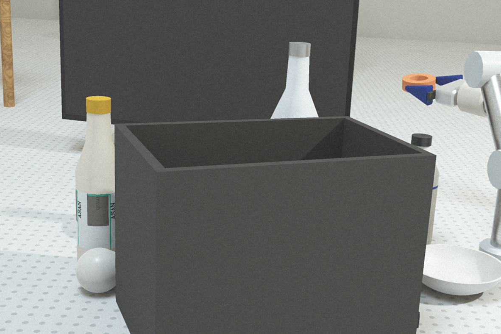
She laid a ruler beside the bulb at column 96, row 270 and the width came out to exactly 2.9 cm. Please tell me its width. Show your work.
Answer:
Real size ≈ 2.9 cm (as stated)
So the width is 2.9 cm.
